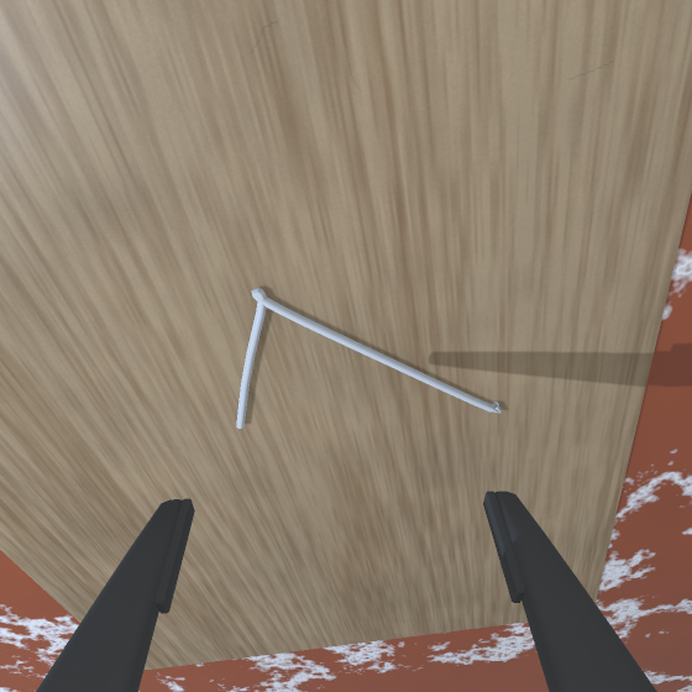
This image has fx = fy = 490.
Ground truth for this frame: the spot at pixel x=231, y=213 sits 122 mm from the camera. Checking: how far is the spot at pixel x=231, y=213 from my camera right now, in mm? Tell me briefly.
122 mm.
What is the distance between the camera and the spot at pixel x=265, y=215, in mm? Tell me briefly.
It's 123 mm away.
